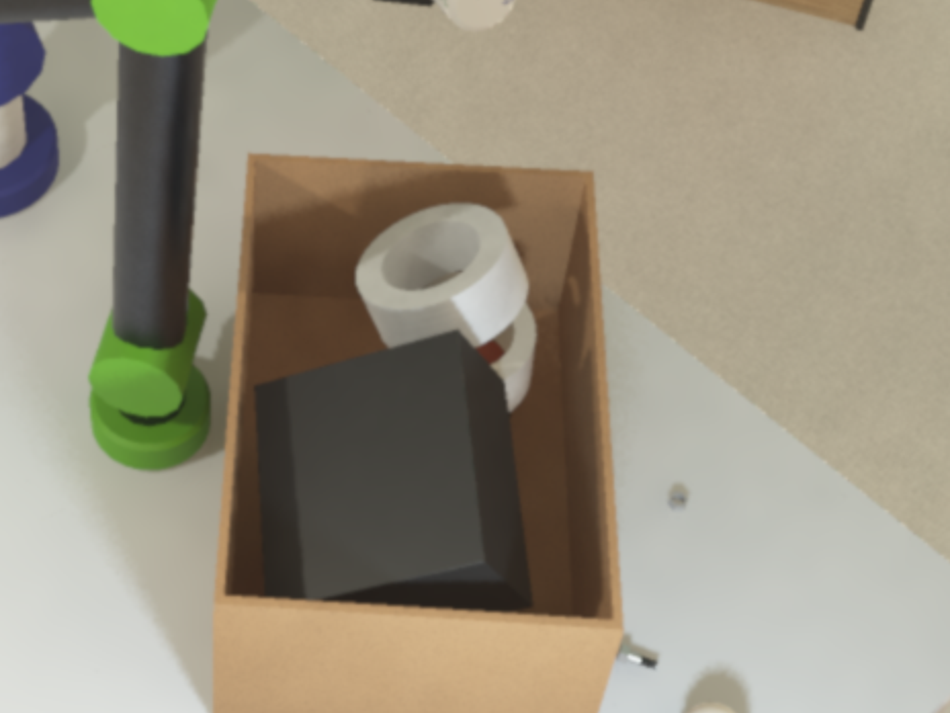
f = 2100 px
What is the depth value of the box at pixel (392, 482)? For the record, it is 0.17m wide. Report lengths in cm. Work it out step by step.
Physical size ≈ 17.0 cm (given)
Edges: (260, 484), (513, 469)
Size in the image = sqrt((513 - 260)^2 + (484 - 469)^2) = 253 px
Distance = focal length * physical size / size in the image = 2100 * 17.0 / 253 = 141.1 cm
